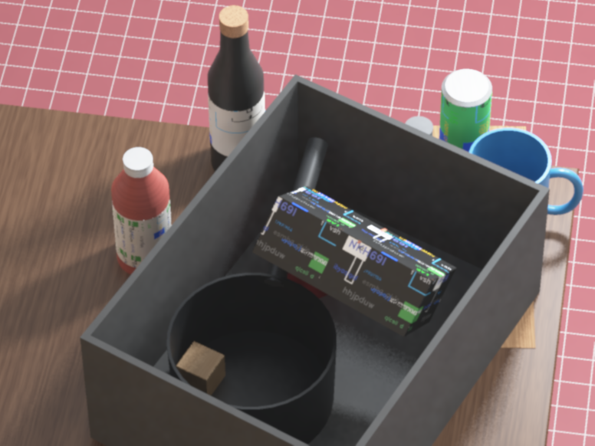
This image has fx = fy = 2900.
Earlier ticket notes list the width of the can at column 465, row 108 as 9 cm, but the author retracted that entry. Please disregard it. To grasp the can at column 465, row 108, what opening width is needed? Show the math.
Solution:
Depth ≈ 306.1 cm
Endpoints: (440, 109), (490, 112)
Size in pixels = √((490 - 440)² + (112 - 109)²) = 50 px
True size = depth × size in pixels / focal length = 306.1 × 50 / 2900 = 5.3 cm
